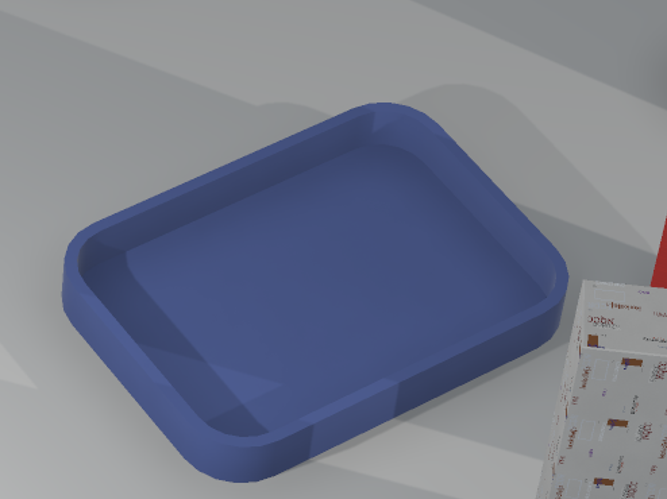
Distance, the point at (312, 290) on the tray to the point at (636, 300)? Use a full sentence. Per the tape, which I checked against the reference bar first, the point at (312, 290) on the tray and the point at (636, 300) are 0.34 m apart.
The Euclidean distance from the point at (312, 290) on the tray to the point at (636, 300) measures 0.34 m.

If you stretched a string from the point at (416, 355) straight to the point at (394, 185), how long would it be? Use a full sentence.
A straight line from the point at (416, 355) to the point at (394, 185) would be 0.13 m long.

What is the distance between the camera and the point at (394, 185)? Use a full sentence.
The camera depth at the point at (394, 185) is 2.38 m.

